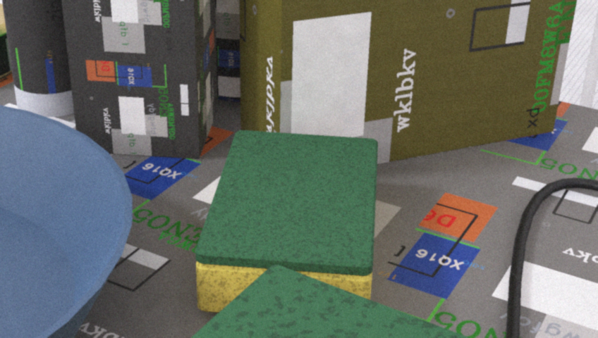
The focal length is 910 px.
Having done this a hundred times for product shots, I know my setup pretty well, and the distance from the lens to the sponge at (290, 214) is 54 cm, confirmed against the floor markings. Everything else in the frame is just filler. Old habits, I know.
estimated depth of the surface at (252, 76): 67.1 cm
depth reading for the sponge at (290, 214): 54 cm
